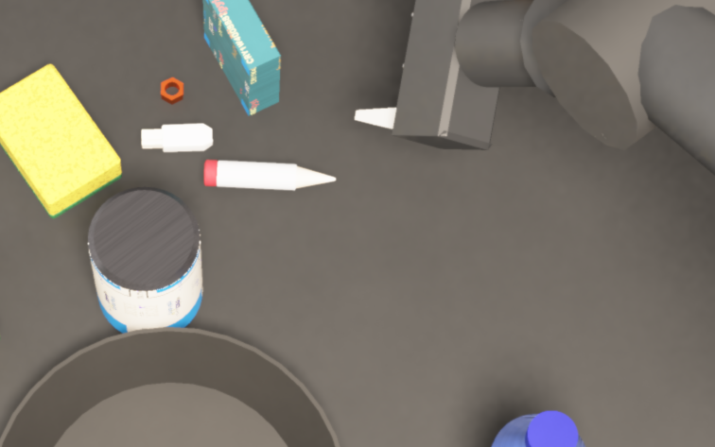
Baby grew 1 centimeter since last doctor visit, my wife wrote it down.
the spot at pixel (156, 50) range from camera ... 155 centimeters
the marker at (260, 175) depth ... 150 centimeters
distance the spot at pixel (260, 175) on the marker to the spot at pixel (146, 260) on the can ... 16 centimeters
